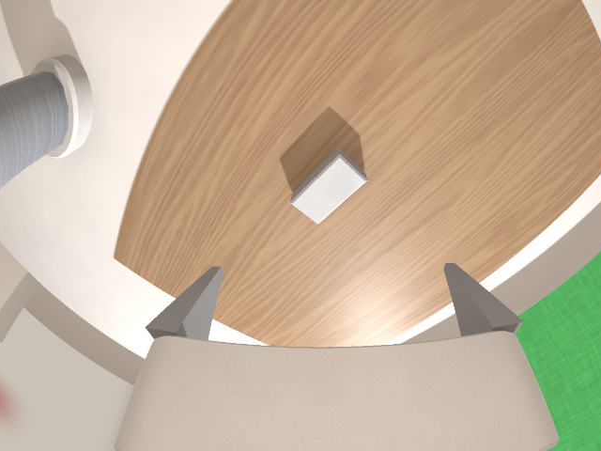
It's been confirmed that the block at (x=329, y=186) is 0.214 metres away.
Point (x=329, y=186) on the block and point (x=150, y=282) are 0.281 metres apart.
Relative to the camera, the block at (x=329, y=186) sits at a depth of 0.214 metres.
